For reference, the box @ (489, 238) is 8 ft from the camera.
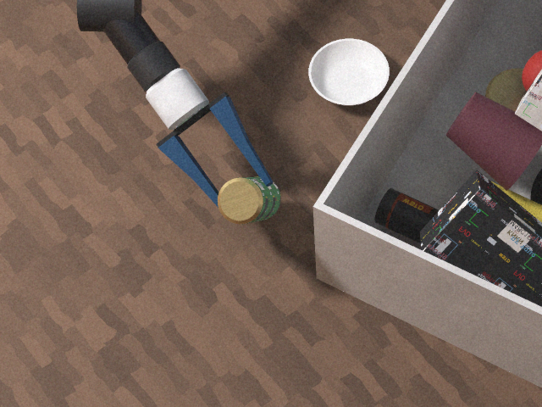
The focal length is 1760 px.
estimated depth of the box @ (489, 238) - 8 ft
